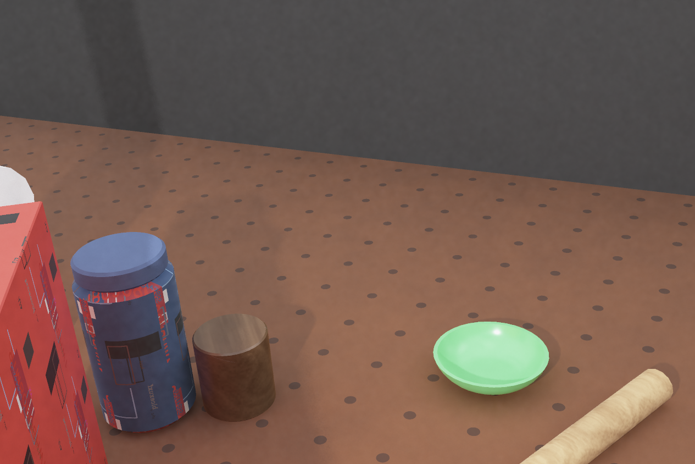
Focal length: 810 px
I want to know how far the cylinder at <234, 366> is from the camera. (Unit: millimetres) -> Roughly 571 mm
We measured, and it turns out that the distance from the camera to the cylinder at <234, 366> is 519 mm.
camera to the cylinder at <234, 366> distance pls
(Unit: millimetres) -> 519 mm
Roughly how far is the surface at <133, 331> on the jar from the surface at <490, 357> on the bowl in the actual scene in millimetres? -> Roughly 249 mm
